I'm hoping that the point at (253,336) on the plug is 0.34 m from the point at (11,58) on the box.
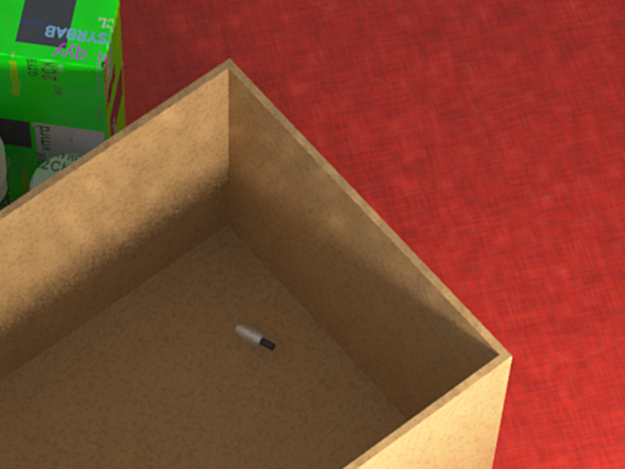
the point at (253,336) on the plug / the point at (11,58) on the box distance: 0.28 m
